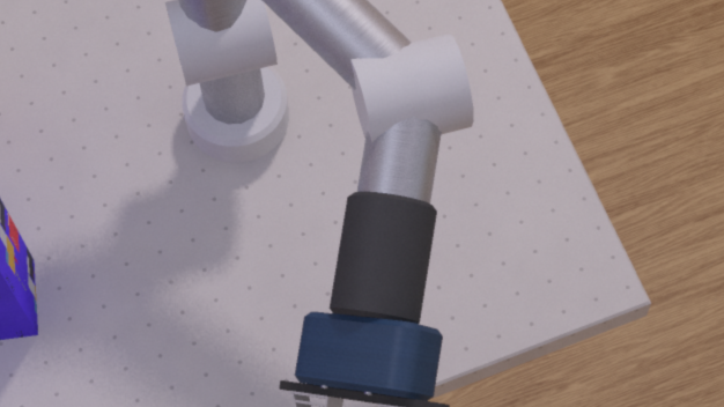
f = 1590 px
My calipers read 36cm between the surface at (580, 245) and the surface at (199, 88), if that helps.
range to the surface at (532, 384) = 246.1cm.
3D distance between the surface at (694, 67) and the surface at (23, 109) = 153.1cm.
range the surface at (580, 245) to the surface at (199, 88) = 36cm.
